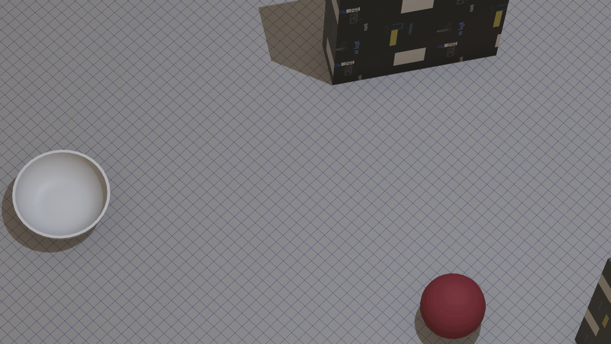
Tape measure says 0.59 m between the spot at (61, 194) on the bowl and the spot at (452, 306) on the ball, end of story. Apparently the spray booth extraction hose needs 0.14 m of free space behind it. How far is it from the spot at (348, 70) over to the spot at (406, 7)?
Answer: 0.18 m
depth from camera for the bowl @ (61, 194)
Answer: 3 m
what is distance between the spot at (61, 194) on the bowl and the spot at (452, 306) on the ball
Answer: 0.59 m
